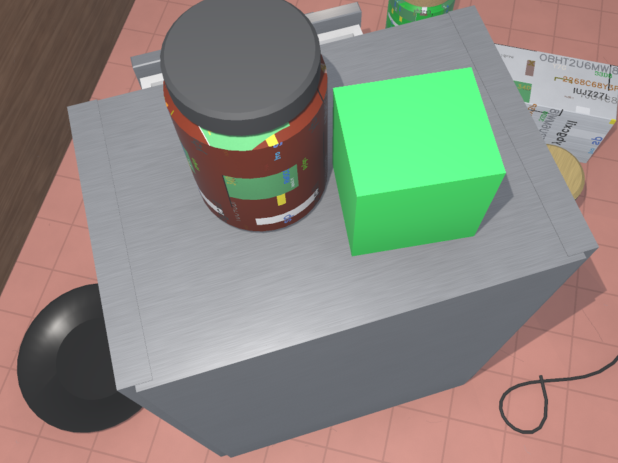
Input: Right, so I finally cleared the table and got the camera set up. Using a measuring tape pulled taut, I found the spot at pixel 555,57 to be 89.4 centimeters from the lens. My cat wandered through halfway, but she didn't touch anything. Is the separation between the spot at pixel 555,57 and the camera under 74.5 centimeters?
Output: No.
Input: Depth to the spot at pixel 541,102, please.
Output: 86.5 centimeters.
